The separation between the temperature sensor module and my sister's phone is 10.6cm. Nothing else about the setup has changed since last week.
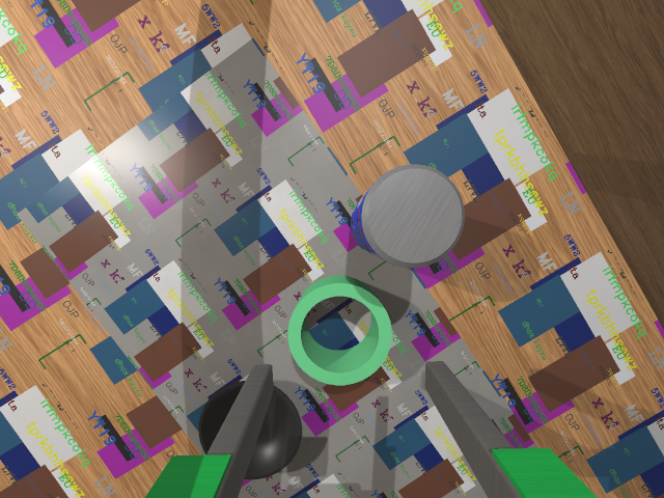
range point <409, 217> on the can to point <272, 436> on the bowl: 29.6cm.
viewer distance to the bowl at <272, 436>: 29.4cm.
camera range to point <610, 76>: 116.7cm.
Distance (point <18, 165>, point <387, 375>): 48.3cm.
